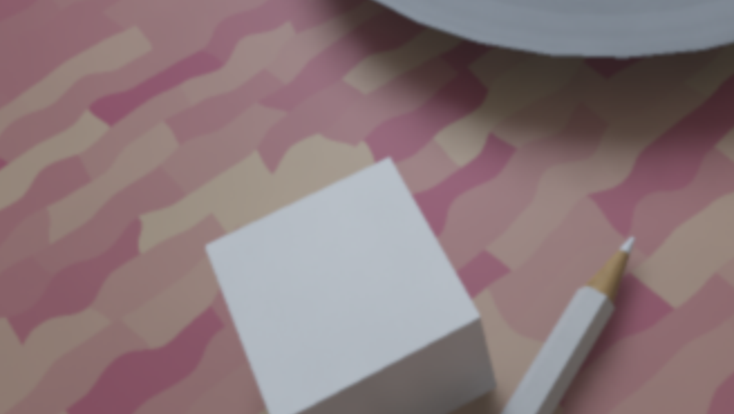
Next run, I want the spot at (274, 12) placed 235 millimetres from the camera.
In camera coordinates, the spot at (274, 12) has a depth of 283 millimetres.
